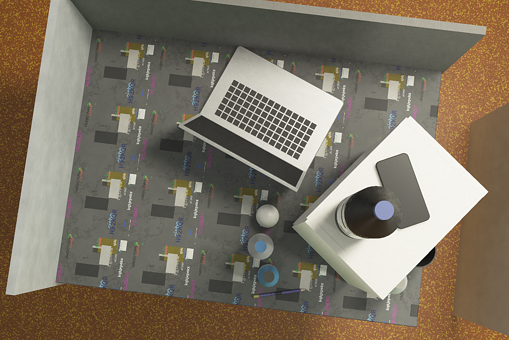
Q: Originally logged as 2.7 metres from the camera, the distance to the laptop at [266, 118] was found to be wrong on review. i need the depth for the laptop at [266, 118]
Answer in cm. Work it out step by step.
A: Real span ≈ 33.5 cm
Edge pixels: (214, 88), (320, 146)
Apparent span = √((320 - 214)² + (146 - 88)²) = 121 px
Focal length ≈ 720 px
Depth = focal length × real span / apparent span = 720 × 33.5 / 121 = 199.3 cm
